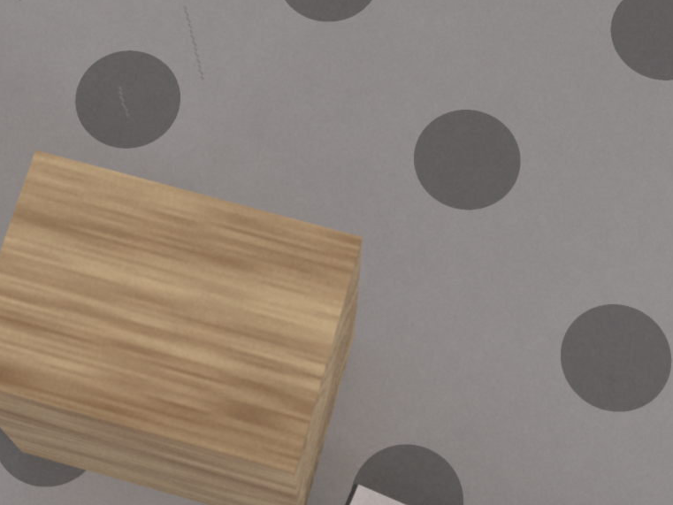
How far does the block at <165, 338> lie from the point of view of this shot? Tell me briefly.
The camera sees the block at <165, 338> at a depth of 11.9 in.
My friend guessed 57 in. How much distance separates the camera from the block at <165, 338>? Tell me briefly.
The depth of the block at <165, 338> is 11.9 in.
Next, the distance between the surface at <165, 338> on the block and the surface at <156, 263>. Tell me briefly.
From the surface at <165, 338> on the block to the surface at <156, 263> it is 0.5 in.
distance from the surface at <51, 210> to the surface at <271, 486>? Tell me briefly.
The 3D distance between the surface at <51, 210> and the surface at <271, 486> comes to 2.5 in.
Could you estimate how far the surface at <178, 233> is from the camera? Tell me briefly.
The surface at <178, 233> sits 12.1 in from the camera.
